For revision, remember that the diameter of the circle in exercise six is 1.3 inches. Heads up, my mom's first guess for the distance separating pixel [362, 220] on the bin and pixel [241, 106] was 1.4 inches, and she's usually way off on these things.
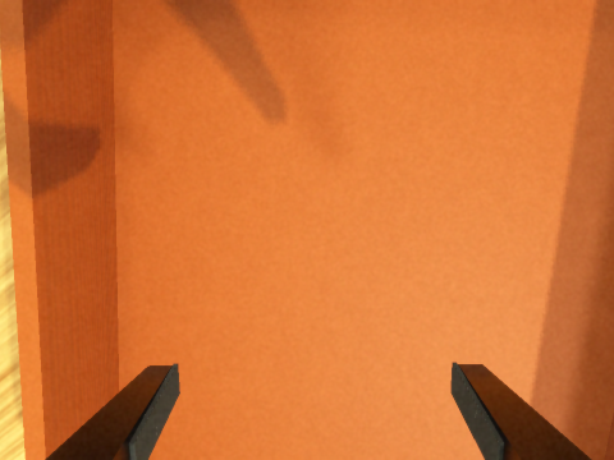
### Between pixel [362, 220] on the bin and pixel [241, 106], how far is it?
~2.3 inches.

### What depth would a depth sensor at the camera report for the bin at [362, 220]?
~7.6 inches.

